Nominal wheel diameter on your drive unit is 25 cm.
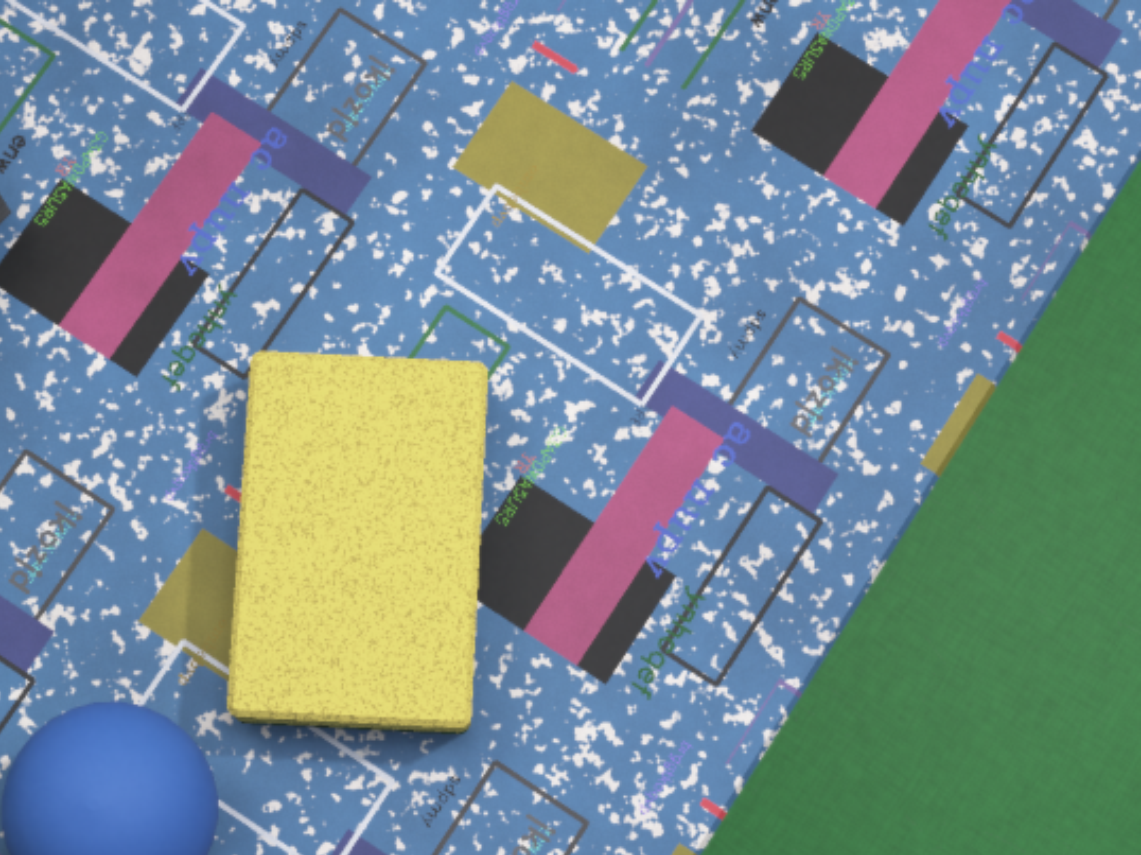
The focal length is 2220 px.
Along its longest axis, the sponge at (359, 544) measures 11.4 cm.
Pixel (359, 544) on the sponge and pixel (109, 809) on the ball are 11.2 cm apart.
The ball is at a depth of 62.2 cm.
